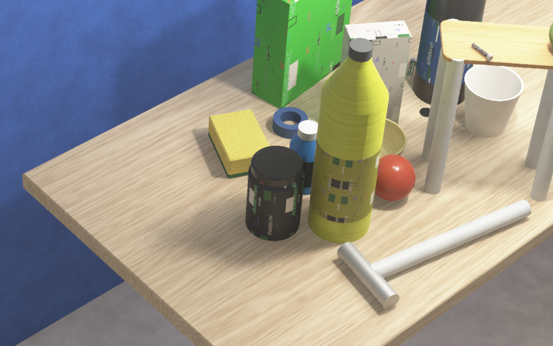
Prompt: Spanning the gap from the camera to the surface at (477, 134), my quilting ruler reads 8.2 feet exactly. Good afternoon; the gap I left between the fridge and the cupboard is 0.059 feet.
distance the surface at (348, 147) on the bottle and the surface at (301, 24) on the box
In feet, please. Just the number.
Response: 1.3

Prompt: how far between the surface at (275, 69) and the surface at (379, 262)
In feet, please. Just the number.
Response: 1.5

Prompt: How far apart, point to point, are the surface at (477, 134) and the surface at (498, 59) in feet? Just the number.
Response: 1.1

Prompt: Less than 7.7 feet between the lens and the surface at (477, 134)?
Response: no

